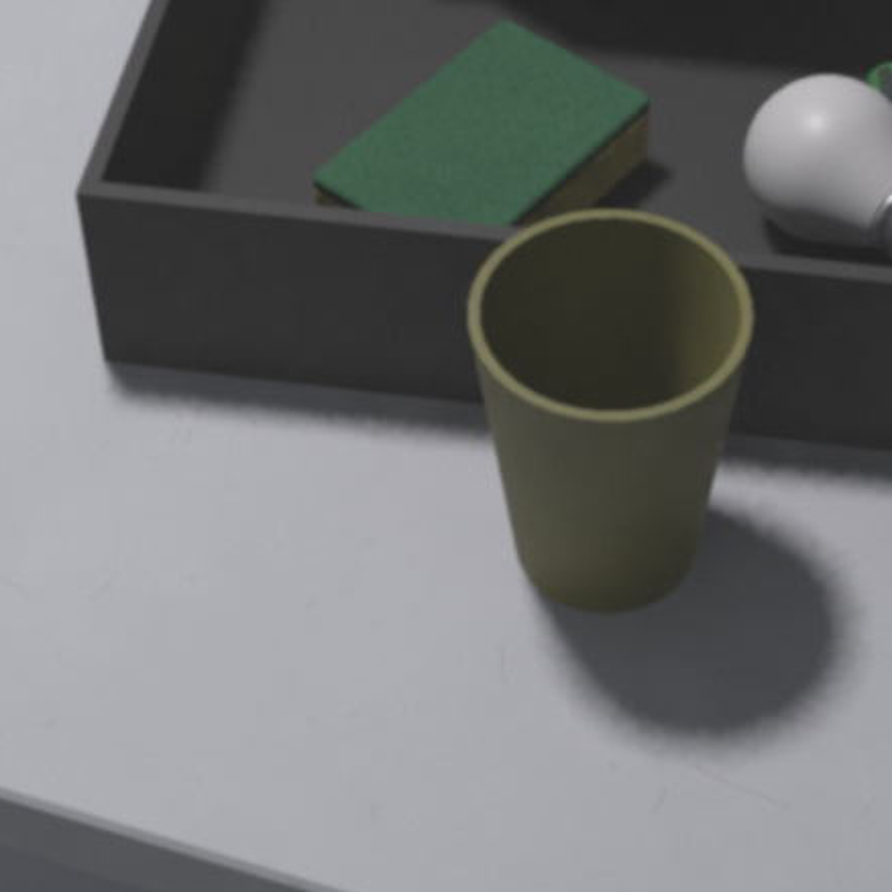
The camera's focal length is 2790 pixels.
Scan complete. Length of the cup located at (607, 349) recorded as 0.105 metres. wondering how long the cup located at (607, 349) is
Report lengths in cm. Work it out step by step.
Physical size = 10.5 cm (your figure)
So the length is 10.5 cm.
